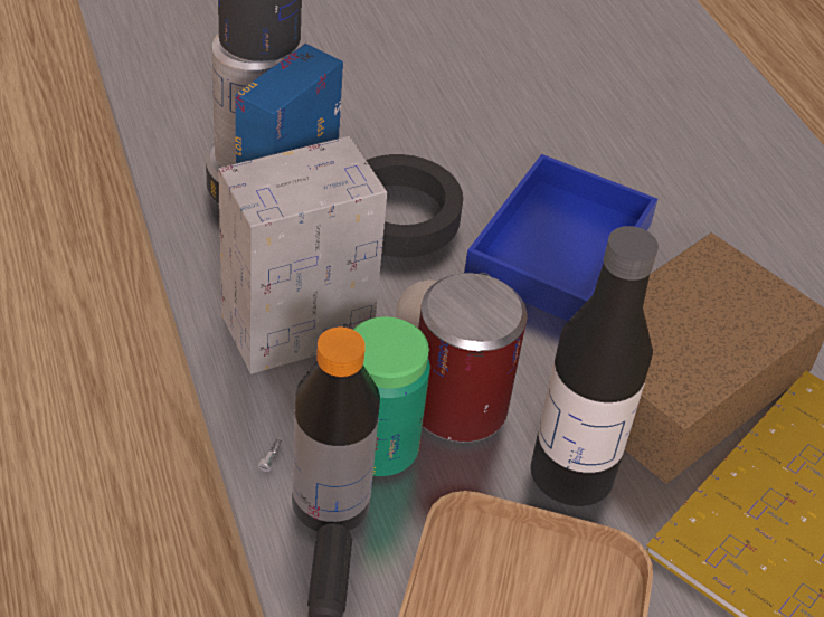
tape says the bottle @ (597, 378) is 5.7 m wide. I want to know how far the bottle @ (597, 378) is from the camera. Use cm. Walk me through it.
5.7 m can't be right, so I'll go by the picture.
True size ≈ 5.7 cm
Edges: (556, 354), (645, 376)
Size in the image = sqrt((645 - 556)^2 + (376 - 354)^2) = 92 px
Focal length ≈ 1380 px
Distance from the camera = focal length * true size / size in the image = 1380 * 5.7 / 92 = 85.5 cm
